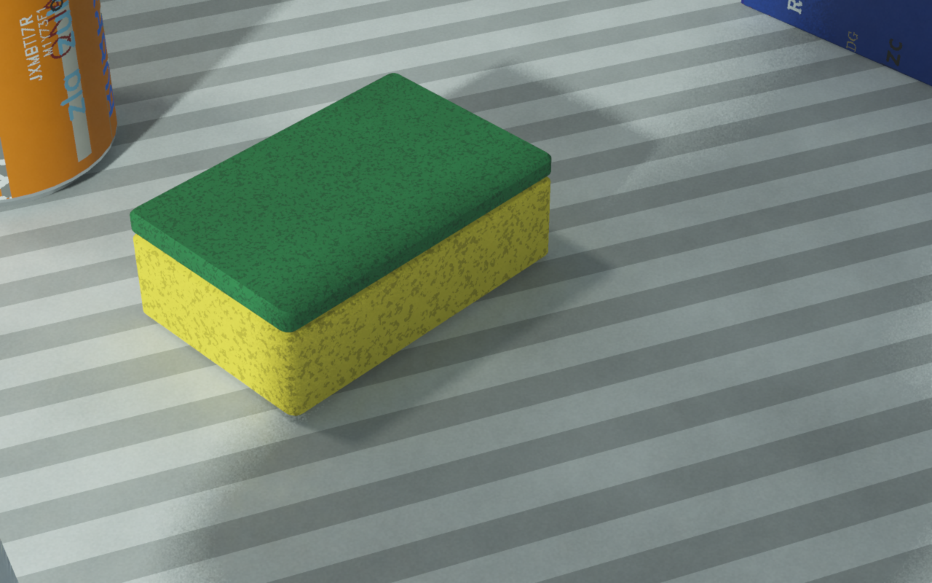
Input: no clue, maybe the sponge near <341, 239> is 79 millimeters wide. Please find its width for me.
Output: 64 millimeters
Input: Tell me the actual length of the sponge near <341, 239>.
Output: 96 millimeters
